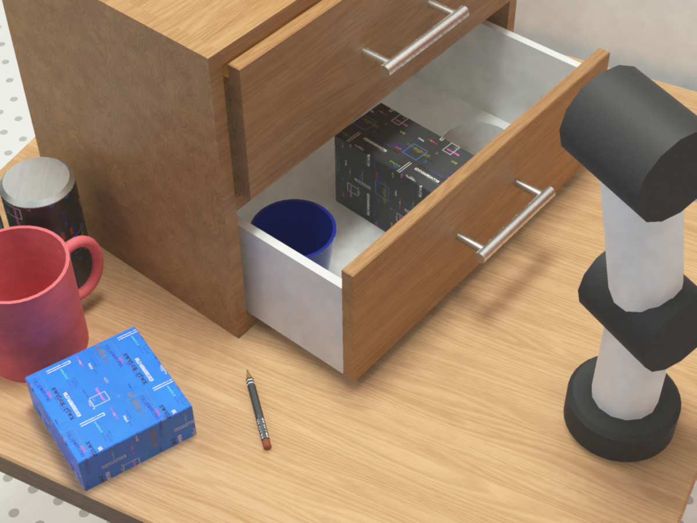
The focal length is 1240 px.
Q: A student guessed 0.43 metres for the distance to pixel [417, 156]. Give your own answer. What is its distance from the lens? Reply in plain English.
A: The z-distance from the camera to pixel [417, 156] is 1.14 metres.
